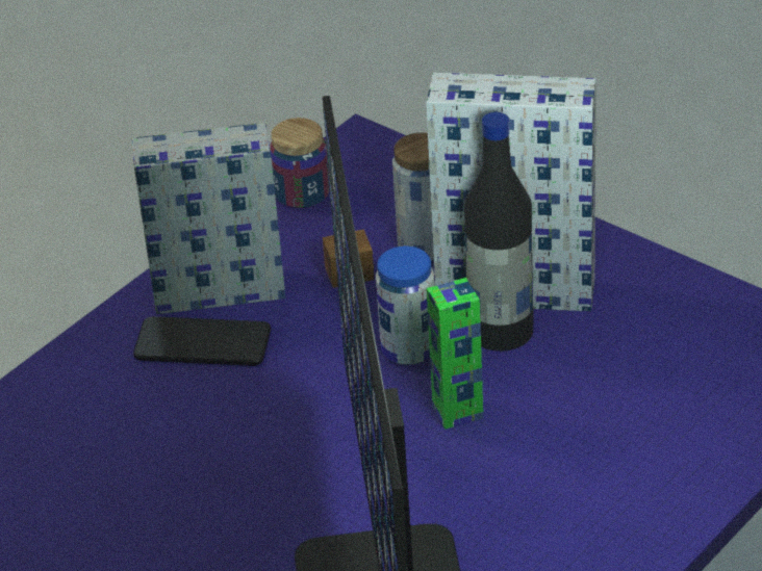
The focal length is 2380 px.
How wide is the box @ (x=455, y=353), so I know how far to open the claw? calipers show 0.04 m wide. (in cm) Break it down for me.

Real size ≈ 4.0 cm (as stated)
No estimate is needed, so the answer is 4.0 cm.
